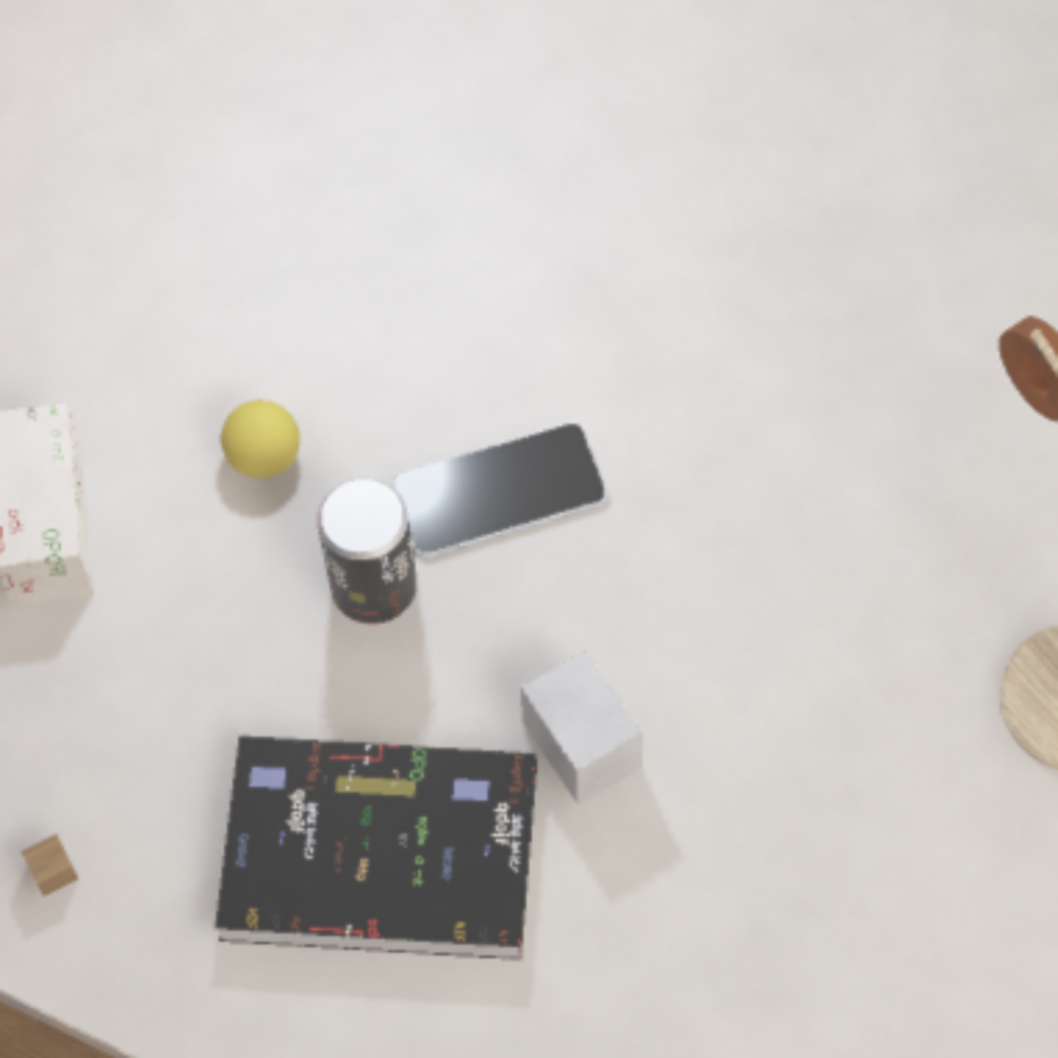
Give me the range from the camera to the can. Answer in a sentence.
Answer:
The camera is 2.23 m from the can.
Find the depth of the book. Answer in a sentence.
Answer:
It's roughly 2.24 m from the lens.
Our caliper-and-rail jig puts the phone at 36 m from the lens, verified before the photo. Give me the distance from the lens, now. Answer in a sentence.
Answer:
About 2.38 m, going by the photo. Is 36 m a typo?
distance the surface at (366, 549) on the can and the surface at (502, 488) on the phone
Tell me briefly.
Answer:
Around 0.18 m.
